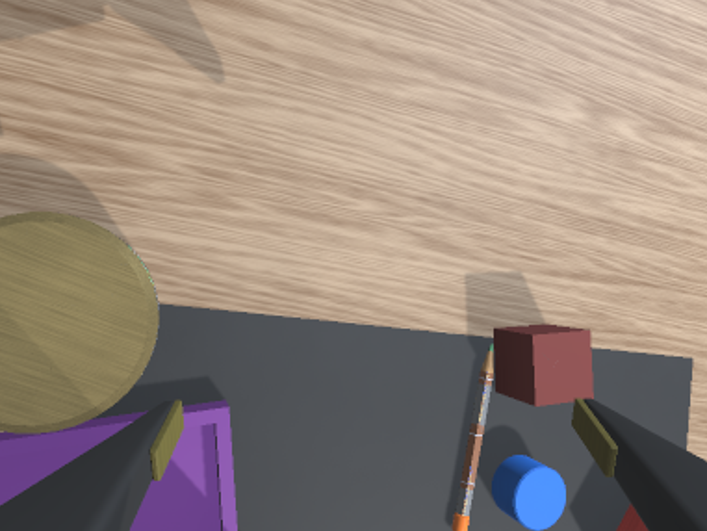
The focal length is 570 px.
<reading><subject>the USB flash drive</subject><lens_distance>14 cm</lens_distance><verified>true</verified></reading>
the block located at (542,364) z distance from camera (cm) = 28.7
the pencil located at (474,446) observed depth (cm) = 30.6
